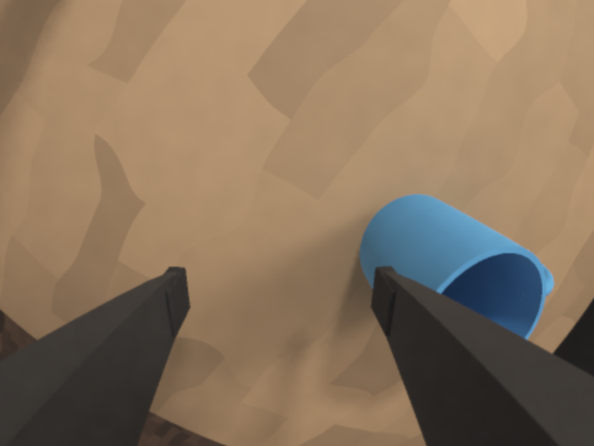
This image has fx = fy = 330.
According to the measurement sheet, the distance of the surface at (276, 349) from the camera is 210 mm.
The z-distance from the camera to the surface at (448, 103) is 168 mm.
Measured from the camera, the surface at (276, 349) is 210 mm away.
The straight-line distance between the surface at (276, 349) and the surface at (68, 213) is 163 mm.
